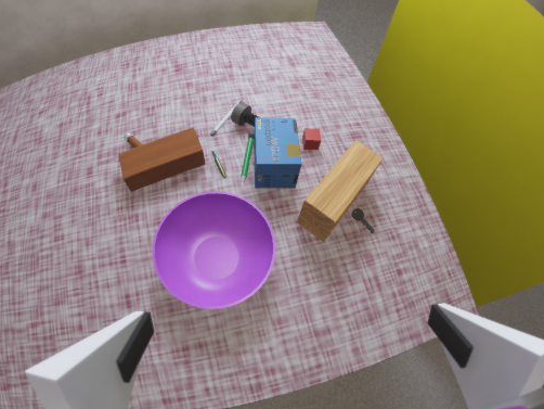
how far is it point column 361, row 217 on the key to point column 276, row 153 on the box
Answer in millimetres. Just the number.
160
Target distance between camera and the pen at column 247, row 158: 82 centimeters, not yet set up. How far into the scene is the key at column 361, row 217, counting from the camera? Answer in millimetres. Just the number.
461
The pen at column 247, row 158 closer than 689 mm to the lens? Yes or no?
yes
